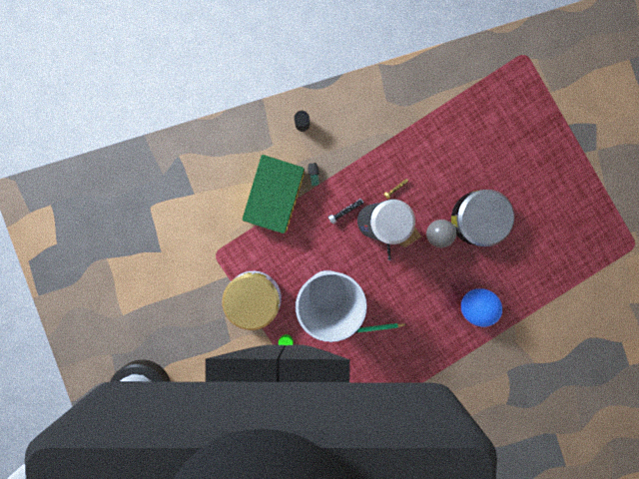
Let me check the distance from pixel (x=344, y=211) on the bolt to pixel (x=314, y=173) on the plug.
7.4 centimetres.
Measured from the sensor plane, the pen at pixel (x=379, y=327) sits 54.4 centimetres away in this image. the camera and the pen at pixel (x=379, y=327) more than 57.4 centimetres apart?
No.
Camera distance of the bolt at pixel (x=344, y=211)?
52.7 centimetres.
